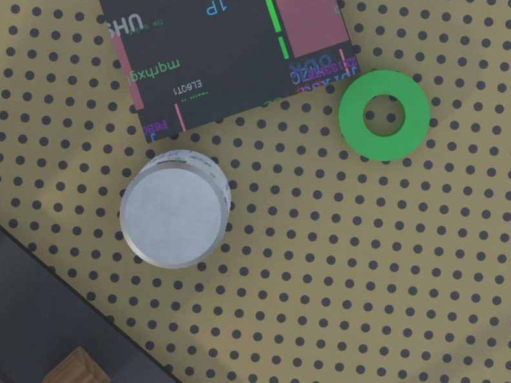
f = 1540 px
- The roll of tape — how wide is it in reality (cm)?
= 6.9
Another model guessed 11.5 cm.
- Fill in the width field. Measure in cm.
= 6.9
